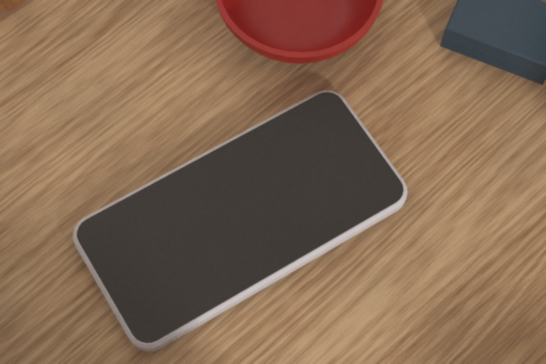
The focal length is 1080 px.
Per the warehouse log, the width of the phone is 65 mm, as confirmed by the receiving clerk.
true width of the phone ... 65 mm
